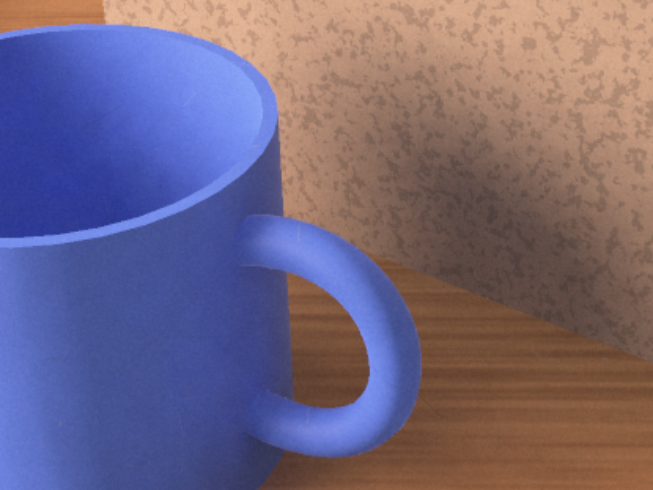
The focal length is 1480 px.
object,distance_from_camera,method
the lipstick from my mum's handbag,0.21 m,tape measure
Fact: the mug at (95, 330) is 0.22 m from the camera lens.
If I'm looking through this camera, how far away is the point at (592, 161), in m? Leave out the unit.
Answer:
0.269
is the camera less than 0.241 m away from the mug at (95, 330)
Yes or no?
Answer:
Yes
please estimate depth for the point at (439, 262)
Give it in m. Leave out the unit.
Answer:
0.306
